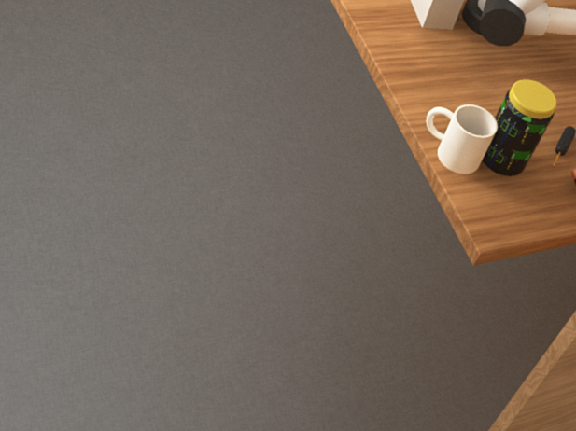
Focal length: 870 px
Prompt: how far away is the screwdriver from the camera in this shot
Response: 1.41 m.

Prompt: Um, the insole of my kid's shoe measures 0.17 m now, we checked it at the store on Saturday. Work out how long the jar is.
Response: 0.15 m.

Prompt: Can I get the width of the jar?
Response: 0.07 m.

